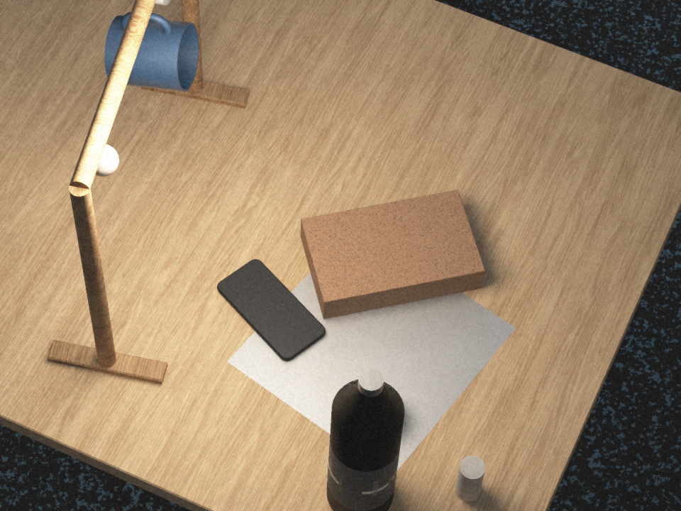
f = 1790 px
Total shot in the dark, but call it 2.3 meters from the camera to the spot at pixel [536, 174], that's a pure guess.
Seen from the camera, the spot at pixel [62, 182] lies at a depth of 2.6 meters.
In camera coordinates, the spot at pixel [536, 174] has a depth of 2.6 meters.
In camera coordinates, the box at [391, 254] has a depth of 2.5 meters.
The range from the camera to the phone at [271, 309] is 2.5 meters.
